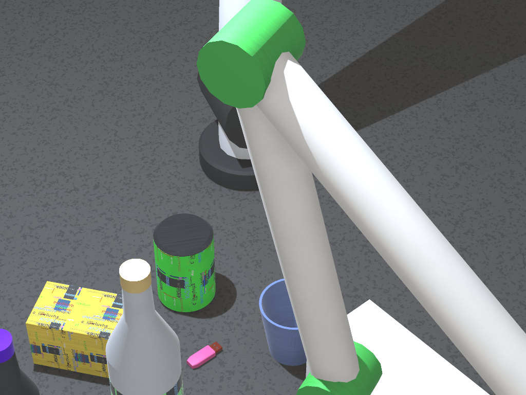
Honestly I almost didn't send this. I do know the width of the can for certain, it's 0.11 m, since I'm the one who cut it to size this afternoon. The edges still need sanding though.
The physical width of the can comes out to 0.11 m.
